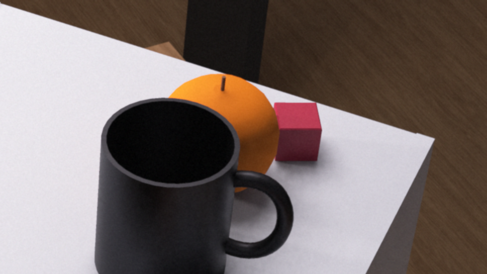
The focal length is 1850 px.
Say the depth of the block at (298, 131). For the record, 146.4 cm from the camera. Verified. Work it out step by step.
Depth = 146.4 cm (given)
So the depth is 146.4 cm.
